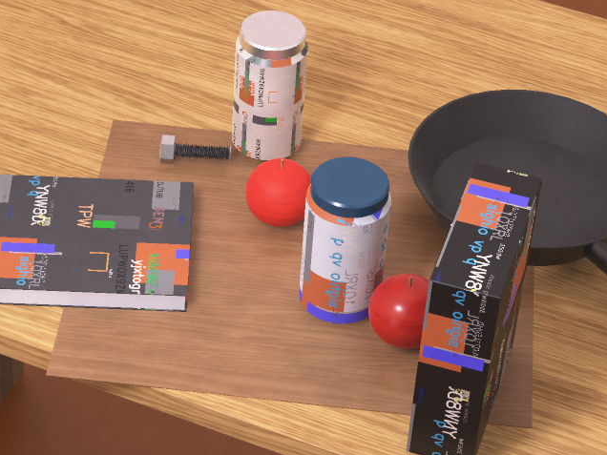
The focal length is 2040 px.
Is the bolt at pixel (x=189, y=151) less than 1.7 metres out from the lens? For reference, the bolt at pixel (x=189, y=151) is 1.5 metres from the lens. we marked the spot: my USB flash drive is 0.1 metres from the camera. yes
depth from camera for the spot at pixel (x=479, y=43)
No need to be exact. approximately 1.6 metres
